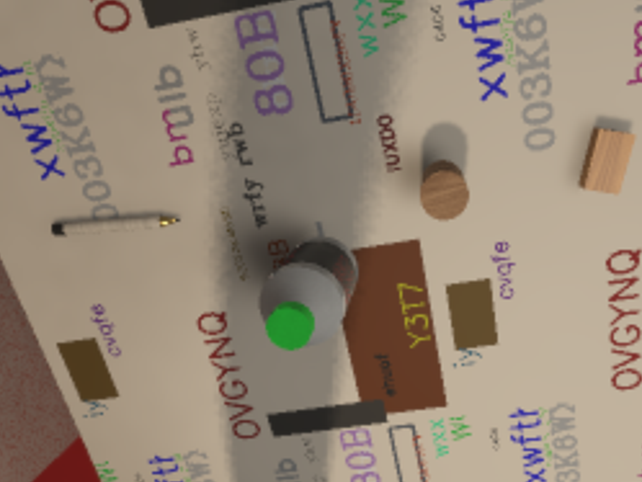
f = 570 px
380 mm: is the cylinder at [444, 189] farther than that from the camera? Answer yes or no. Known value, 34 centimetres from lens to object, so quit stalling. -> no
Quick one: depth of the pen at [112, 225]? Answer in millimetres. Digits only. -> 436
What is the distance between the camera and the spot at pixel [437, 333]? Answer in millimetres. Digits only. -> 420
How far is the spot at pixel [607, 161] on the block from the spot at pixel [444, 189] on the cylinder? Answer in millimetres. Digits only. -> 113
